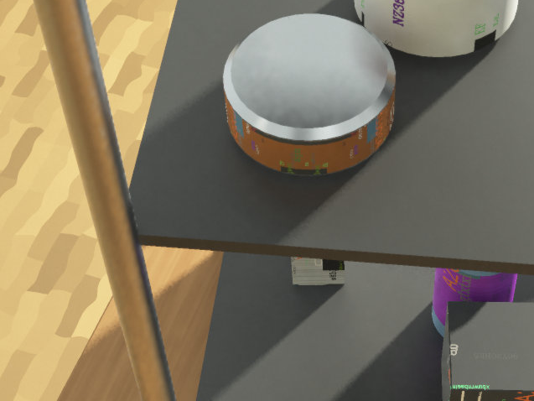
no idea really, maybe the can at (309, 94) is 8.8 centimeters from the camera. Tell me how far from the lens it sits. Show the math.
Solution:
Real span ≈ 8.2 cm
Opposite edges: (225, 94), (394, 94)
Apparent span = 394 − 225 = 169 px
Focal length ≈ 1250 px
Distance from the camera = focal length × real span / apparent span = 1250 × 8.2 / 169 = 60.7 cm
